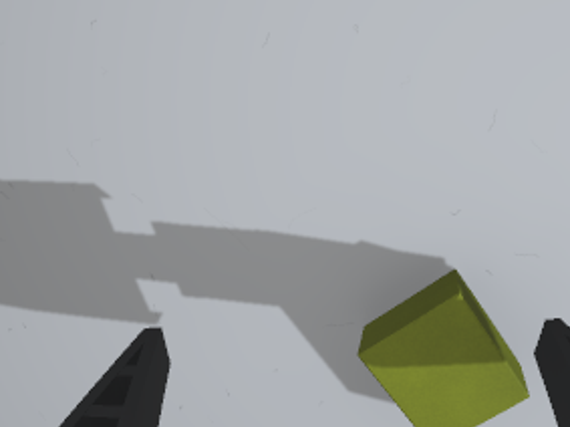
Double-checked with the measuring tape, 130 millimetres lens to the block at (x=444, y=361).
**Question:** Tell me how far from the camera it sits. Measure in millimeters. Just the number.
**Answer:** 130

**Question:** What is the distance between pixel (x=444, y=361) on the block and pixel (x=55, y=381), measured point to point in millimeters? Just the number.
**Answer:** 136

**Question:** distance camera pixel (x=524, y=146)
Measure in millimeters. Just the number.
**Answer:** 131

